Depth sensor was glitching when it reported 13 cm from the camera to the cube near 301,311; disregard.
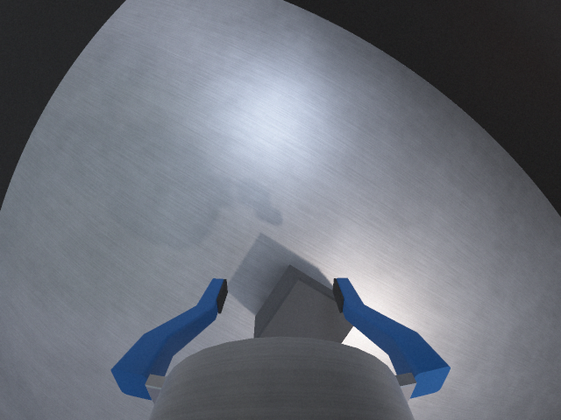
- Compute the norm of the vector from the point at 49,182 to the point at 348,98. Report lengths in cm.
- 31.6 cm
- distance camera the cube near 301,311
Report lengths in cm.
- 17.3 cm
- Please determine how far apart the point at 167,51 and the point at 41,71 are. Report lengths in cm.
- 175.2 cm
